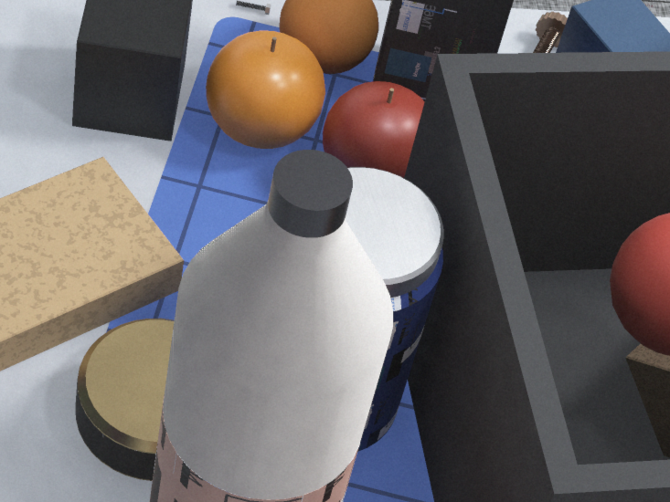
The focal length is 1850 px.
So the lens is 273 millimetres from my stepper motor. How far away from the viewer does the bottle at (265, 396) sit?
roughly 720 millimetres

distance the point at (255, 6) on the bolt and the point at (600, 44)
roughly 222 millimetres

